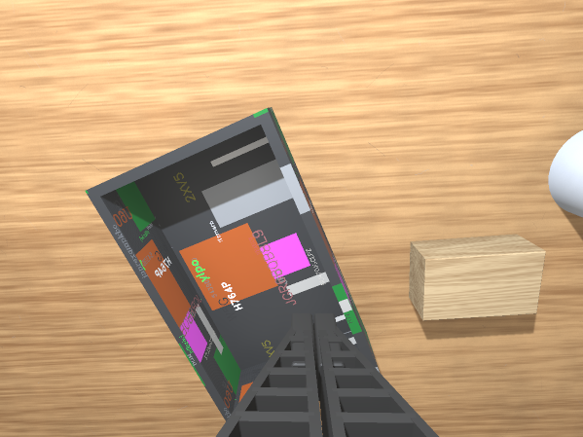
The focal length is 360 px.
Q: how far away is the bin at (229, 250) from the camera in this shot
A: 31.1 centimeters
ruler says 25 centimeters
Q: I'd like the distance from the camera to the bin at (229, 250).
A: 25 centimeters
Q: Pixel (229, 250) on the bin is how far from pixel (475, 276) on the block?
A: 15.8 centimeters
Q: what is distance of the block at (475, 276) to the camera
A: 22.4 centimeters
